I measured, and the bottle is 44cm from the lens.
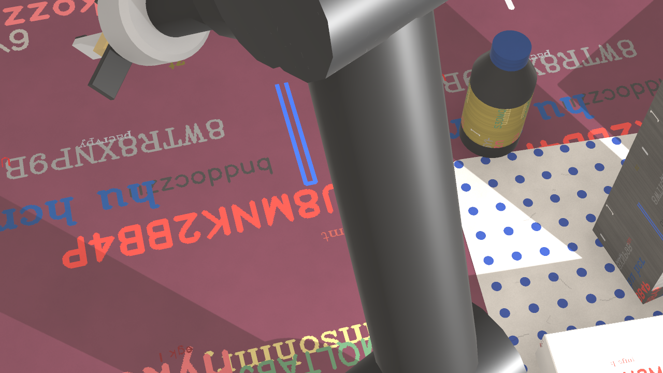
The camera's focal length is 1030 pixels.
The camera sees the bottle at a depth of 44cm.
